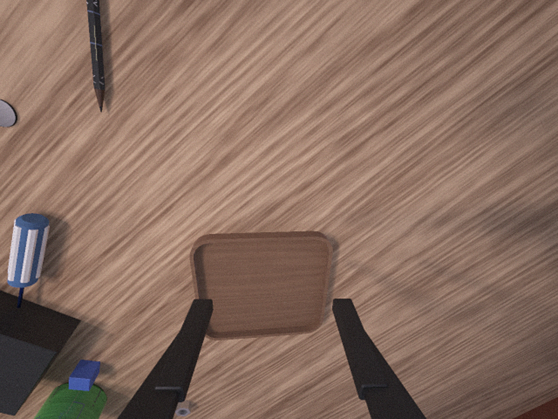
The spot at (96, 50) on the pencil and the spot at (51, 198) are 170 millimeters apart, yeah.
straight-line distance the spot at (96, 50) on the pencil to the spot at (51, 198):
170 millimeters
